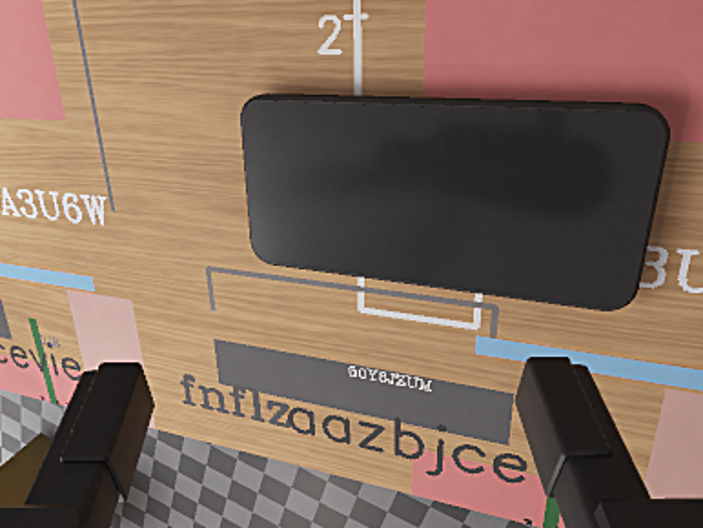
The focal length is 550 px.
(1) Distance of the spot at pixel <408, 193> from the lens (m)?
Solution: 0.202m
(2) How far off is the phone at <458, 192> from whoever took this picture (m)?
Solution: 0.196m
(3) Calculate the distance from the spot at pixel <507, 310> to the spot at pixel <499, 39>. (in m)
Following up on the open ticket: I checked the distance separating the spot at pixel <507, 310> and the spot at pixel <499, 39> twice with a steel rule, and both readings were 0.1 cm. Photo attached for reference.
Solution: About 0.1m, going by the photo. Is 0.1 cm a typo?
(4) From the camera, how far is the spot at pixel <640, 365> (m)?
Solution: 0.211m
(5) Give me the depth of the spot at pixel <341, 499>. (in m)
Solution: 0.292m
